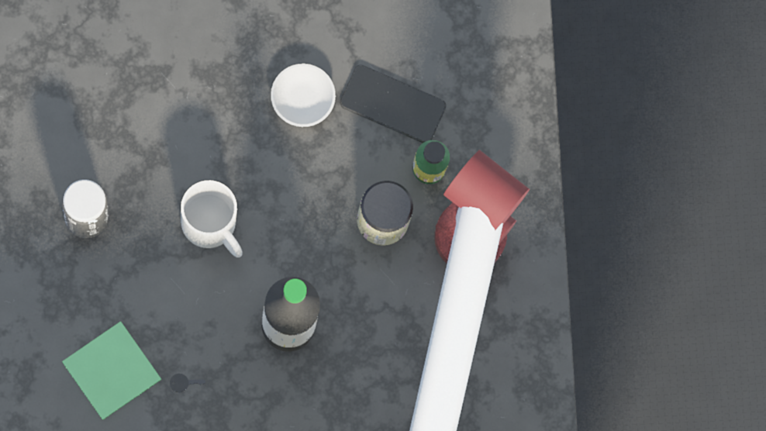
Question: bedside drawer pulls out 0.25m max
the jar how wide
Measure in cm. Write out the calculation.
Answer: Distance from the camera ≈ 522.9 cm
Edge pixels: (63, 211), (107, 206)
Span in the image = sqrt((107 - 63)^2 + (211 - 206)^2) = 44 px
Focal length ≈ 3750 px
Physical span = distance from the camera * span in the image / focal length = 522.9 * 44 / 3750 = 6.1 cm
